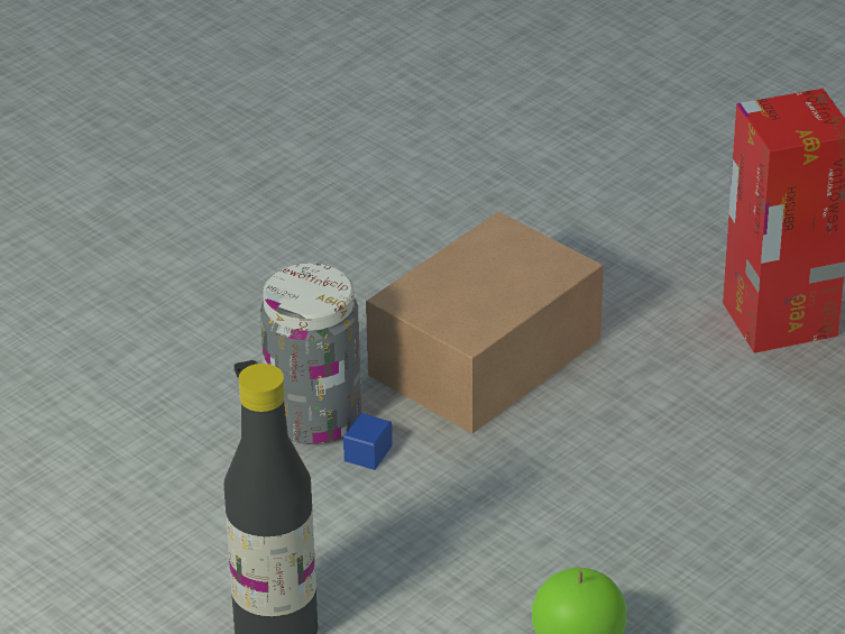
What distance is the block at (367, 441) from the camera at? About 224 centimetres.
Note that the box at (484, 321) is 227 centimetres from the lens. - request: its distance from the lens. 227 centimetres.
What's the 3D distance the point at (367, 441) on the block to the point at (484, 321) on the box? About 13 centimetres.
